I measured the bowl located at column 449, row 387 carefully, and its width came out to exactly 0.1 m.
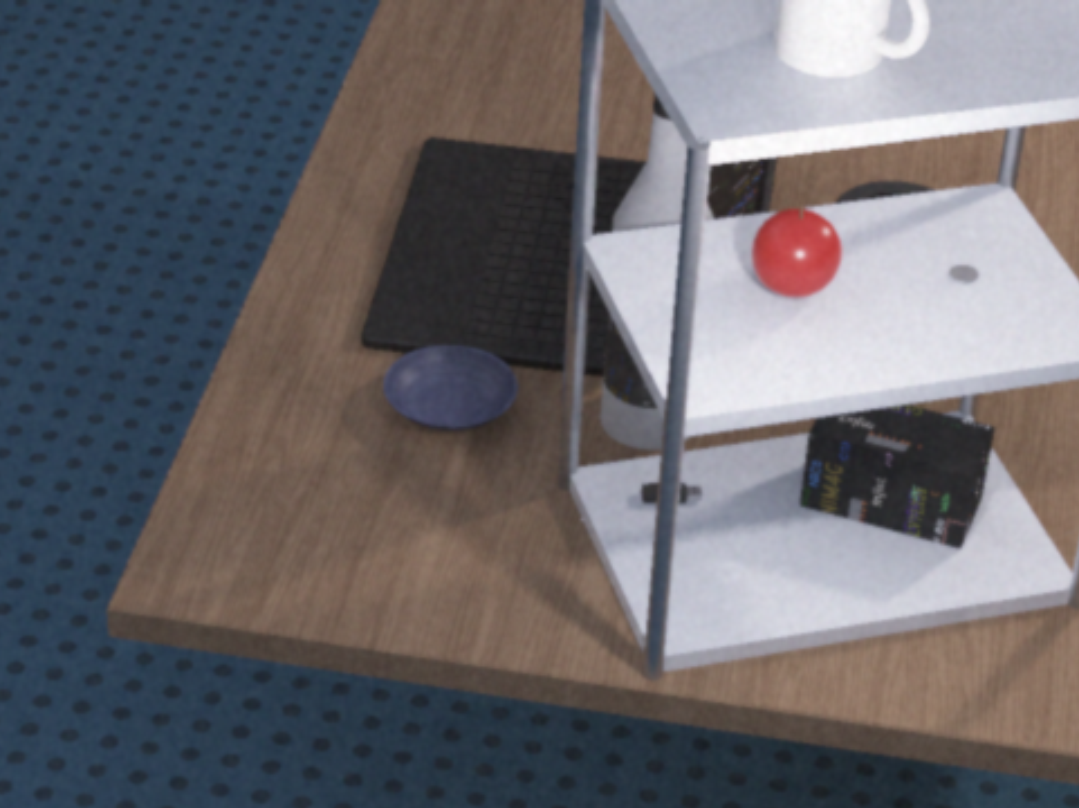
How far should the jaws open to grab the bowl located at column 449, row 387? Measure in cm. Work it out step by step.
Actual size = 10.0 cm (given)
So the width is 10.0 cm.
